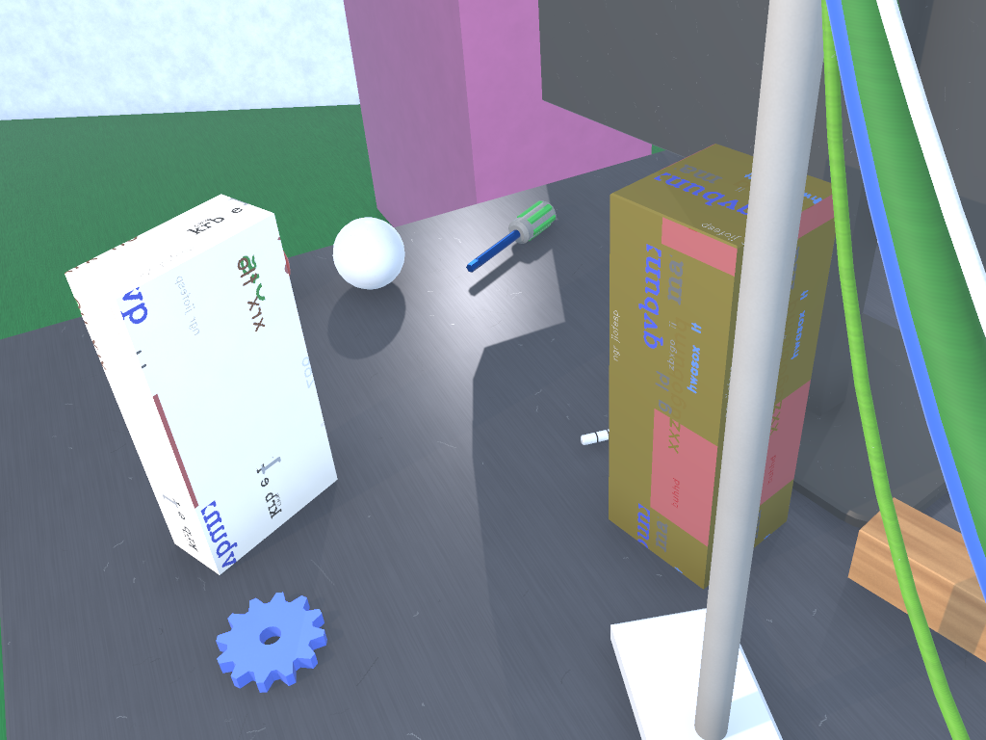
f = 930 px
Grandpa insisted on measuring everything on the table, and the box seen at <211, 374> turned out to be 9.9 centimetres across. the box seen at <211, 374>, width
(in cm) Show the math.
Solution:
Real span ≈ 9.9 cm (your figure)
There's nothing to calculate: the width is 9.9 cm.
